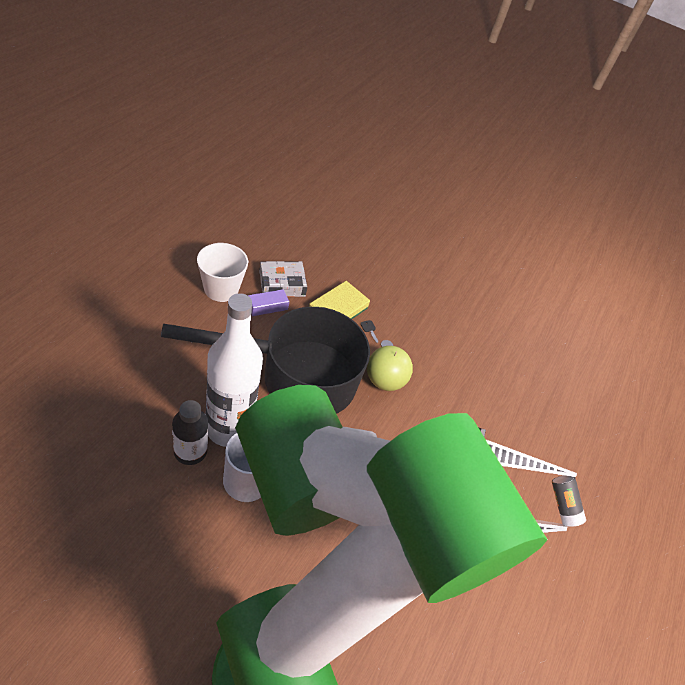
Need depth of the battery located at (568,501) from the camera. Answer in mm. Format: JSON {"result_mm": 690}
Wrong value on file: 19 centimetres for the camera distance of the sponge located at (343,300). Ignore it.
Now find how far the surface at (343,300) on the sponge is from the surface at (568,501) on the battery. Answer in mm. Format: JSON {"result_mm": 625}
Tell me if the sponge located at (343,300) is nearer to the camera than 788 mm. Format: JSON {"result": false}
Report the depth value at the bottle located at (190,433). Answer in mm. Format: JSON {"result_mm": 896}
